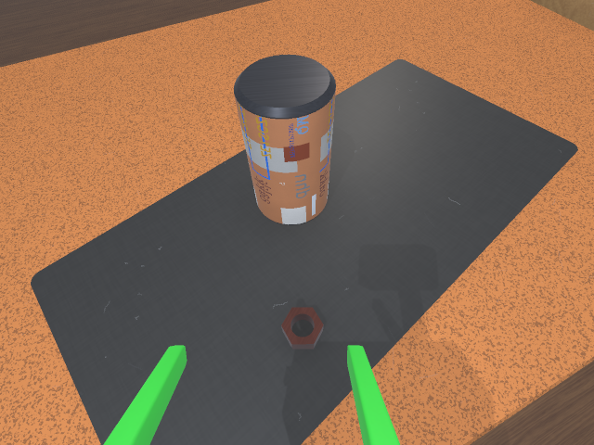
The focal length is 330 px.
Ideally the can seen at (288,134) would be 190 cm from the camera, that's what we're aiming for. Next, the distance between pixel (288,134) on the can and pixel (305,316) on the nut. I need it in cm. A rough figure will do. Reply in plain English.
It's about 13 cm.
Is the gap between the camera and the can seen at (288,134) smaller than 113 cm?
yes
